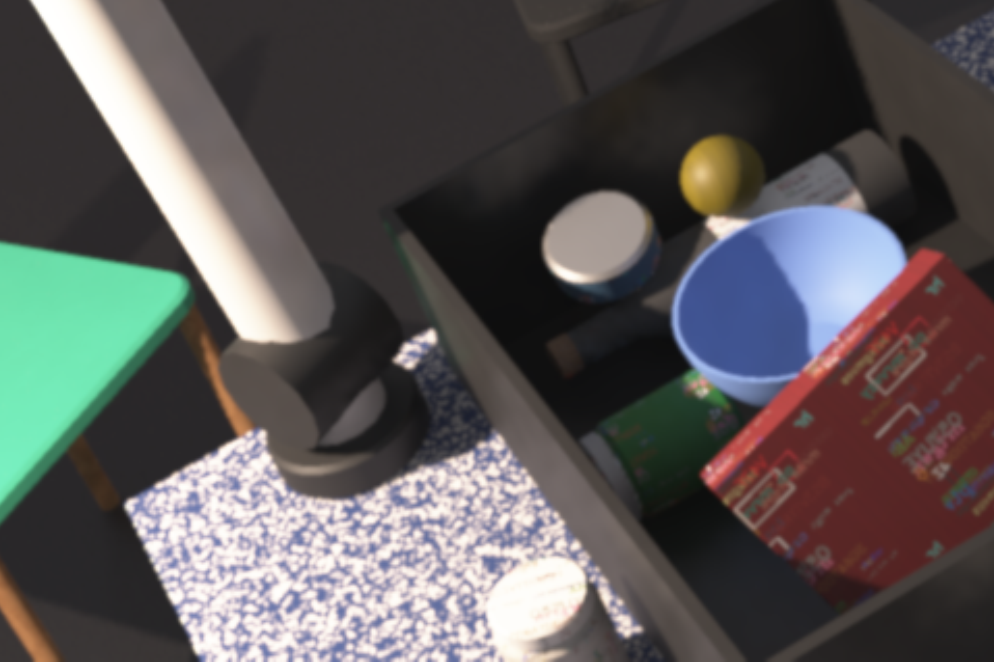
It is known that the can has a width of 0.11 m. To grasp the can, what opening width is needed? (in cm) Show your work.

Physical span = 11.0 cm (given)
So the width is 11.0 cm.
